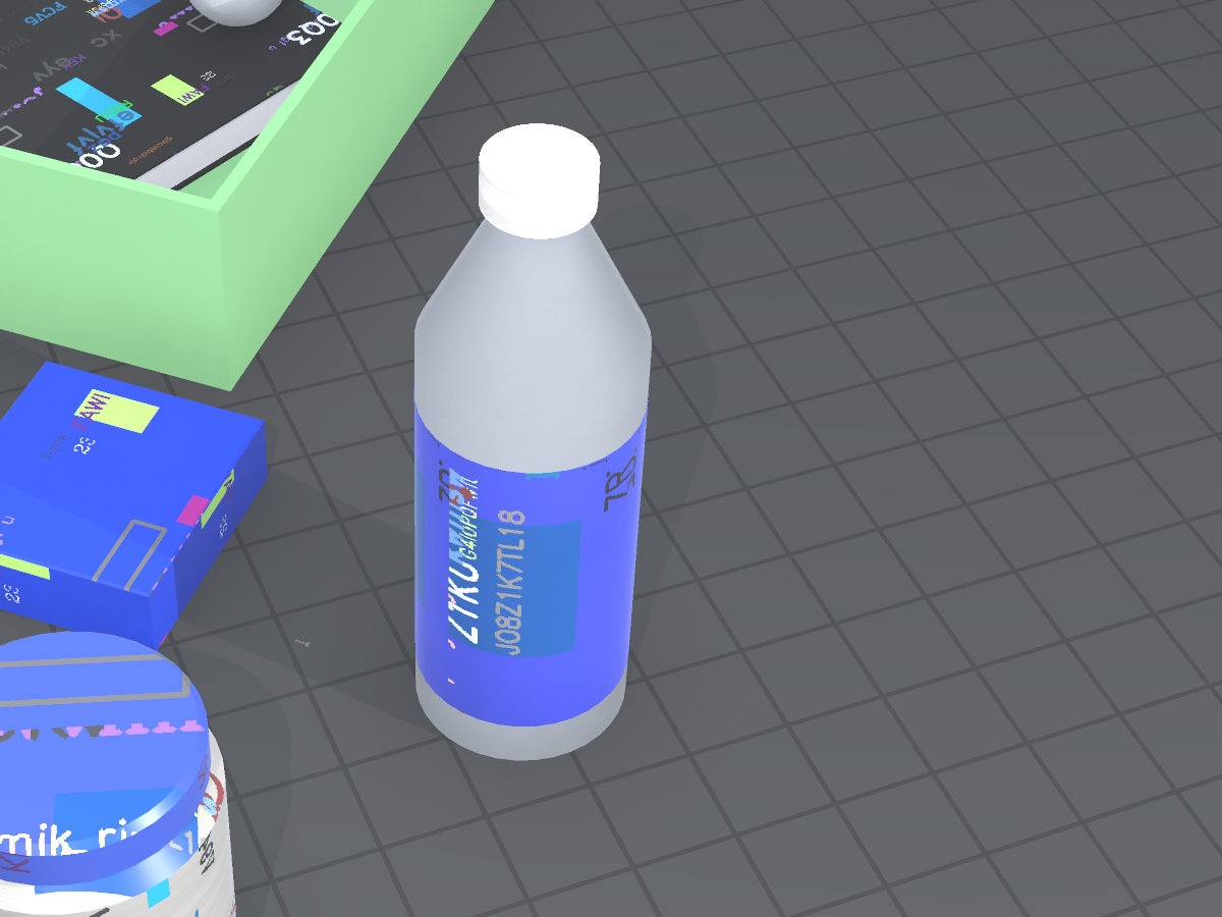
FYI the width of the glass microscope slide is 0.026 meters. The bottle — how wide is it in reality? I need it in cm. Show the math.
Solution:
Distance from the camera ≈ 71.0 cm
Edge pixels: (414, 441), (644, 441)
Size in pixels = 644 − 414 = 230 px
Focal length ≈ 2670 px
Actual size = distance from the camera × size in pixels ÷ focal length = 71.0 × 230 ÷ 2670 = 6.1 cm
